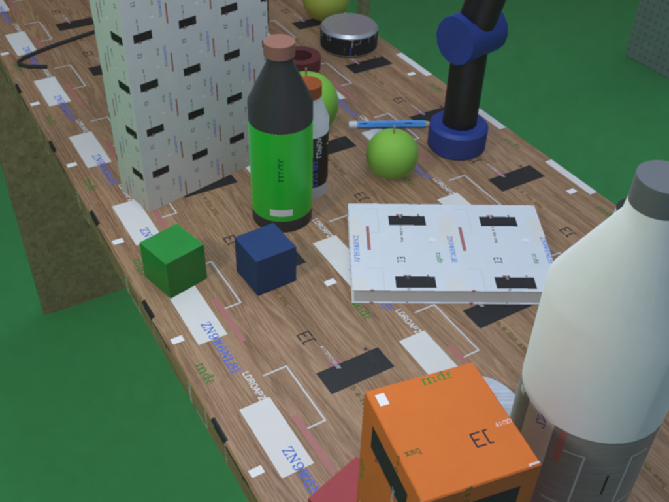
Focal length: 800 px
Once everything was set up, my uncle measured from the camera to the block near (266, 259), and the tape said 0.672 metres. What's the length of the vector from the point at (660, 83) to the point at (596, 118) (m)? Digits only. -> 0.332
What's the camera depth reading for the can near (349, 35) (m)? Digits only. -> 1.02
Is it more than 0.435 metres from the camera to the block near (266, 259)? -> yes
